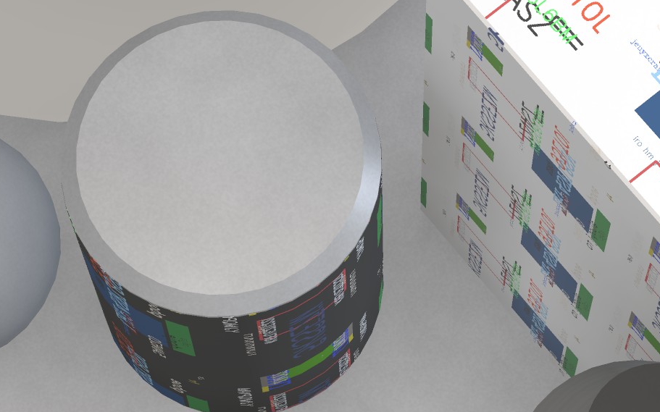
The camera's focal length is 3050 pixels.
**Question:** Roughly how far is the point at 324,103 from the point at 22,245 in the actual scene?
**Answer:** 0.099 m

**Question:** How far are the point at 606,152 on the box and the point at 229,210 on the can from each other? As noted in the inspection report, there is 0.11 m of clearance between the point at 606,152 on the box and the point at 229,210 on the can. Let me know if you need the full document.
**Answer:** 0.11 m

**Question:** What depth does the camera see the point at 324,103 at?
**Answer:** 0.714 m

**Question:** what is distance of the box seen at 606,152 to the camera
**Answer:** 0.633 m

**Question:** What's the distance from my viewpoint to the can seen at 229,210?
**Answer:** 0.707 m

